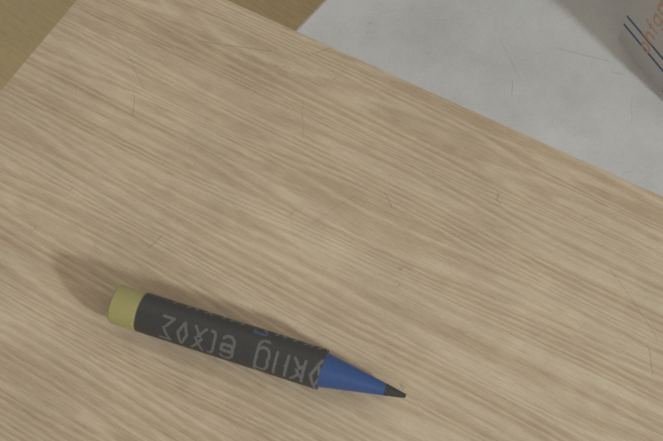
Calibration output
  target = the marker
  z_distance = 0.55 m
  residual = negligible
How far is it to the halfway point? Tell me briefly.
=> That would be 0.275 m.
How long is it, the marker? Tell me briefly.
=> Along its longest axis, the marker measures 0.155 m.
